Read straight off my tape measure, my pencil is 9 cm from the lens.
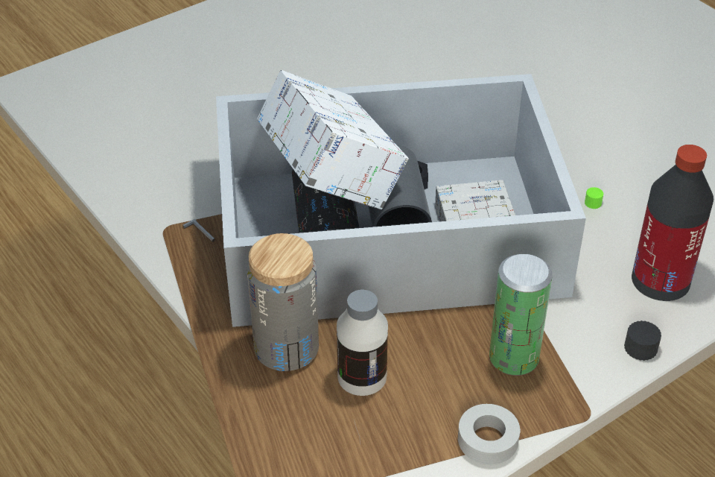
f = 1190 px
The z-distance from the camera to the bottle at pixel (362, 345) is 118 cm.
